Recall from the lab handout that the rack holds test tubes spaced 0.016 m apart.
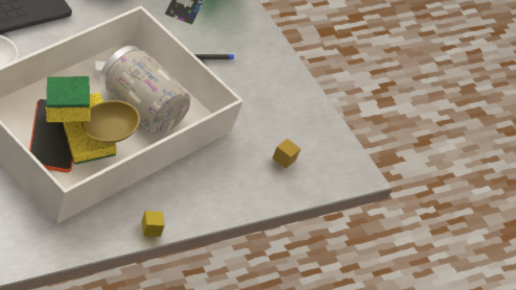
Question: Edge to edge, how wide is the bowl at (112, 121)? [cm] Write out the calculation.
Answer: Depth ≈ 216.2 cm
Opposite edges: (90, 110), (133, 132)
Apparent span = √((133 - 90)² + (132 - 110)²) = 48 px
Focal length ≈ 1360 px
Actual span = depth × apparent span / focal length = 216.2 × 48 / 1360 = 7.6 cm
